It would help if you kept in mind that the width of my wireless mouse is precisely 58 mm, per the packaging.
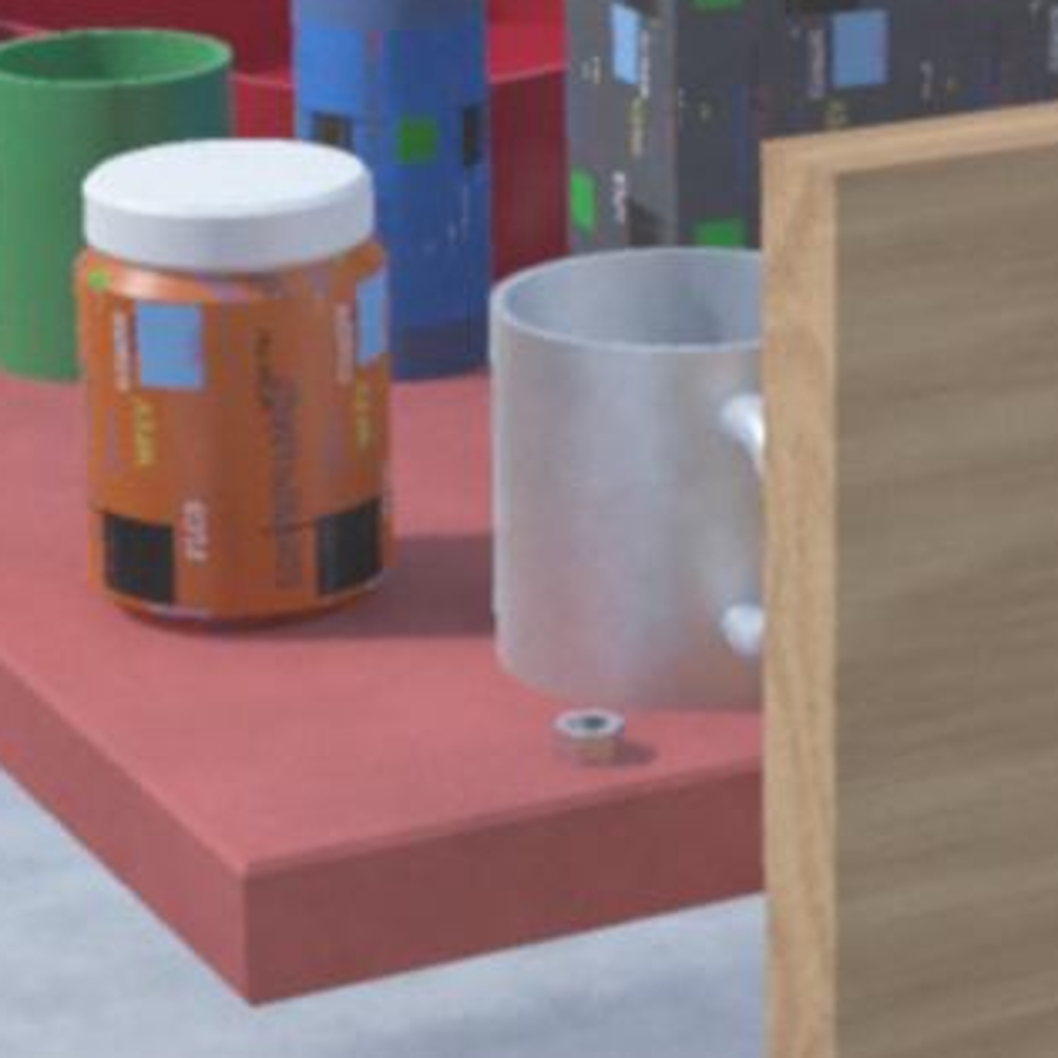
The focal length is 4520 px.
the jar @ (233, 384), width It's about 67 mm across.
